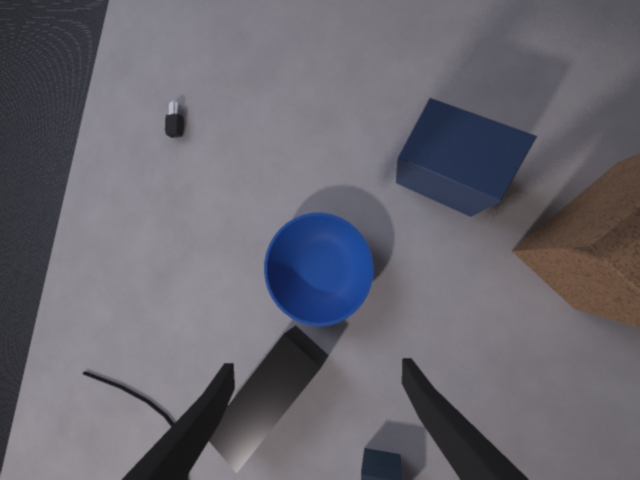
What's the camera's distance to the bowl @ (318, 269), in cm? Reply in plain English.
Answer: Relative to the camera, the bowl @ (318, 269) sits at a depth of 27.9 centimetres.
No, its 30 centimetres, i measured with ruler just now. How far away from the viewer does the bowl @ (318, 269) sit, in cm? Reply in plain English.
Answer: The z-distance from the camera to the bowl @ (318, 269) is 30 centimetres.
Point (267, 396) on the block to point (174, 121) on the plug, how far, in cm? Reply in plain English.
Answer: The straight-line distance between point (267, 396) on the block and point (174, 121) on the plug is 33.5 centimetres.
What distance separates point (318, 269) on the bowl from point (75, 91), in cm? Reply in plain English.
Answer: Going straight from point (318, 269) on the bowl to point (75, 91) covers 239.3 centimetres.
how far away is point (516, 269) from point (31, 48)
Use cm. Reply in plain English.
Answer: The segment joining point (31, 48) and point (516, 269) has a length of 305.9 centimetres.
